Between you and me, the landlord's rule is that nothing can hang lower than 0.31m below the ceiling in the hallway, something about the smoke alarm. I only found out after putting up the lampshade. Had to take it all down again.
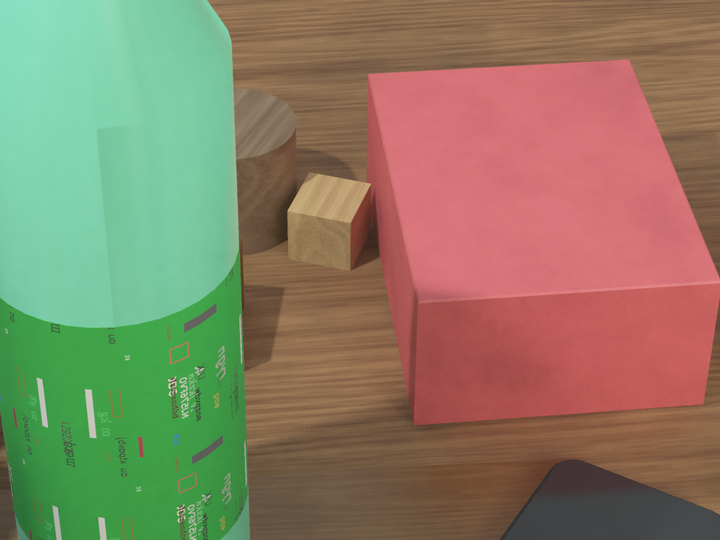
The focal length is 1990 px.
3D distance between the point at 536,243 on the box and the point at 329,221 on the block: 0.12m
